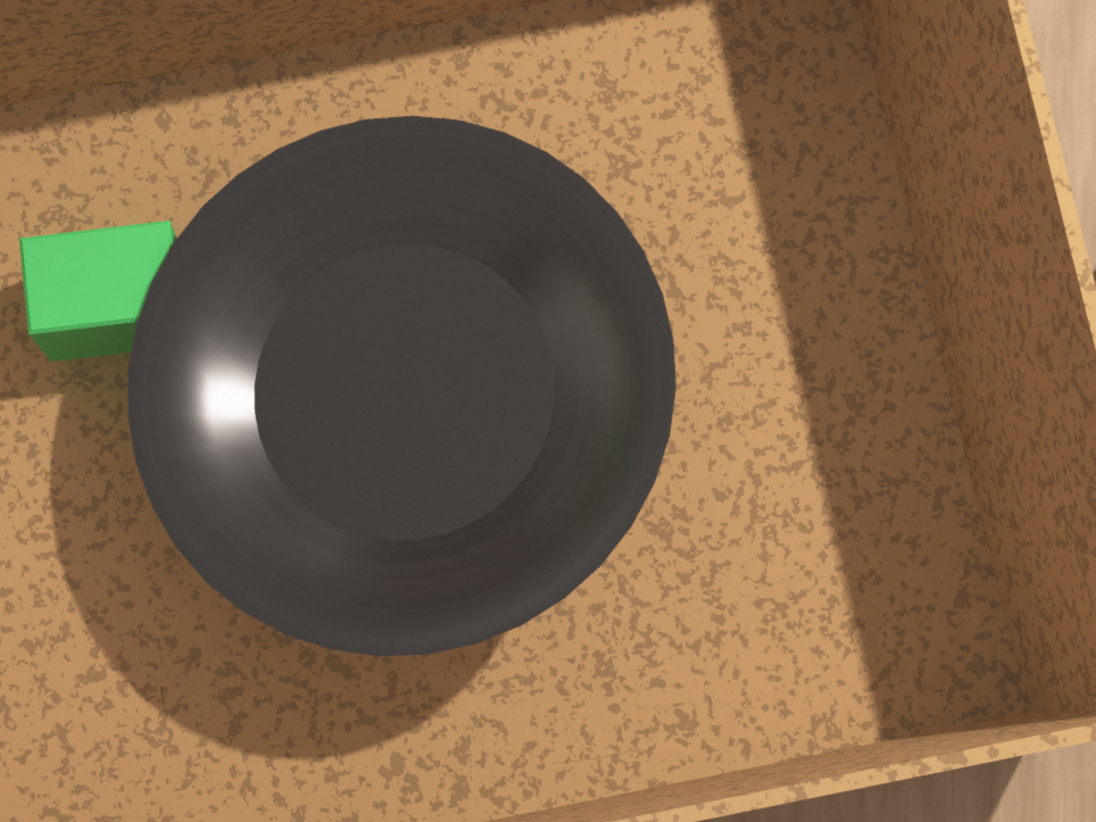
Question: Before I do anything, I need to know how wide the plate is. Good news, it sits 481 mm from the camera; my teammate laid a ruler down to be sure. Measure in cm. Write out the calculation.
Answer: Distance: about 48.1 cm (from the question)
Edges: (129, 385), (675, 385)
Size in the image = 675 - 129 = 546 px
Focal length: about 1940 px
Actual size = distance * size in the image / focal length = 48.1 * 546 / 1940 = 13.5 cm
